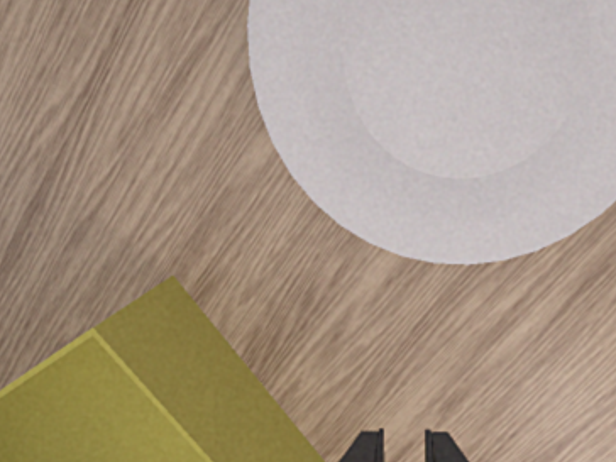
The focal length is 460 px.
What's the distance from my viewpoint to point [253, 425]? 330 mm.
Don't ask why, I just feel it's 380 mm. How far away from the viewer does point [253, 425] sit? 330 mm.
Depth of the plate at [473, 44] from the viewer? 272 mm.
